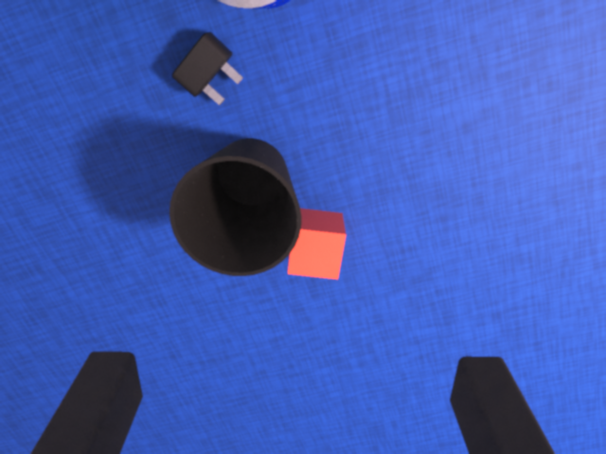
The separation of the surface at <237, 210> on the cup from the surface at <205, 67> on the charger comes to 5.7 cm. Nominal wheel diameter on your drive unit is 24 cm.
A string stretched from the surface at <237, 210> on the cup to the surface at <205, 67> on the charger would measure 5.7 cm.
